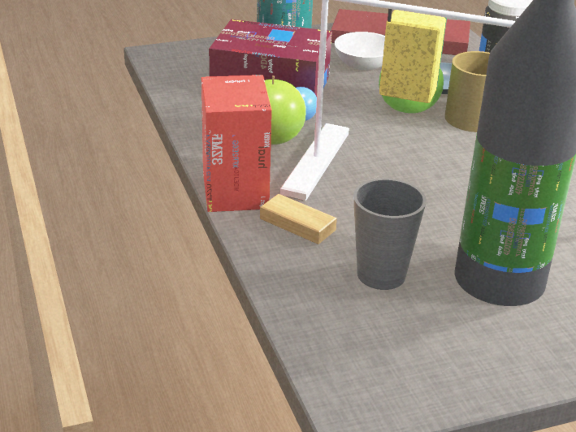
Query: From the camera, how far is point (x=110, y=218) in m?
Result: 2.148
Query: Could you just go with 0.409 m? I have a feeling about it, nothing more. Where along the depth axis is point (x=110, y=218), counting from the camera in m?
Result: 2.148
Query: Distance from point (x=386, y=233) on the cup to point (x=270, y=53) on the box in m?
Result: 0.409
